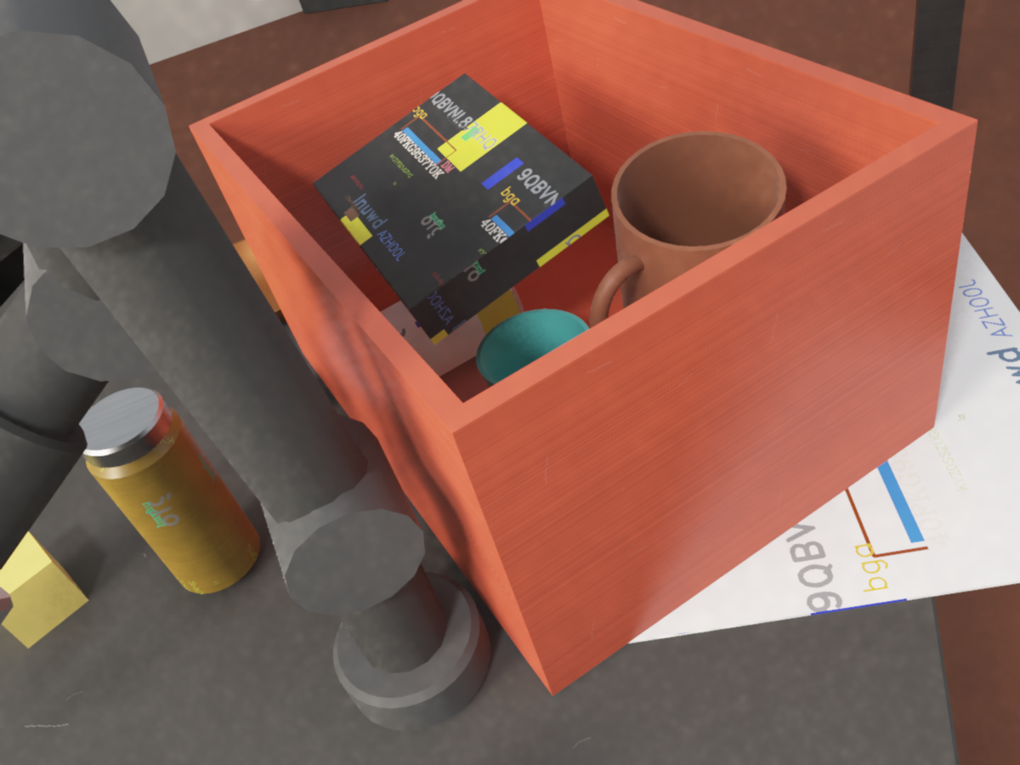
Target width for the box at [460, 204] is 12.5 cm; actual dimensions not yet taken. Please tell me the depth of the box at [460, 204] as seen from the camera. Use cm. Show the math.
Real size ≈ 13.8 cm
Edge pixels: (373, 264), (544, 137)
Apparent size = √((544 − 373)² + (264 − 137)²) = 213 px
Focal length ≈ 910 px
Distance from the camera = focal length × real size / apparent size = 910 × 13.8 / 213 = 59.0 cm
